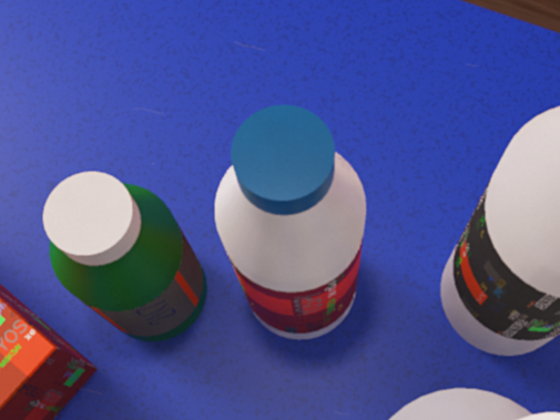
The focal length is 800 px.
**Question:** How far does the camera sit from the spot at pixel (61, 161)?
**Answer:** 16.1 inches.

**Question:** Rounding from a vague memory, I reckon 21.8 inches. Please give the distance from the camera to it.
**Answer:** 16.1 inches.

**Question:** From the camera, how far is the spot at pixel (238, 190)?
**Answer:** 9.9 inches.

